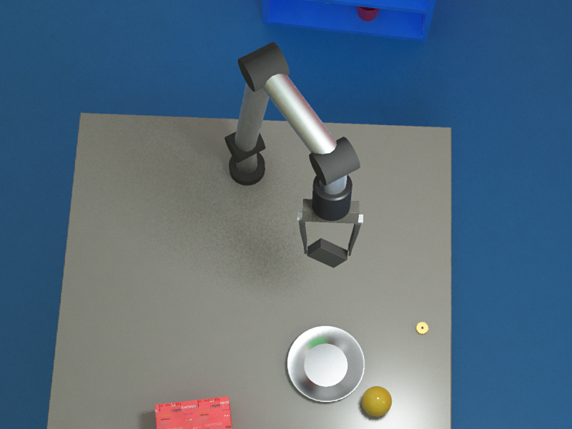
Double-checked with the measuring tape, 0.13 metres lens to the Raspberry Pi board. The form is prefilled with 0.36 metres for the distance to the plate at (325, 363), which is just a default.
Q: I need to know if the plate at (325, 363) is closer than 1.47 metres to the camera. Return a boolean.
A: false
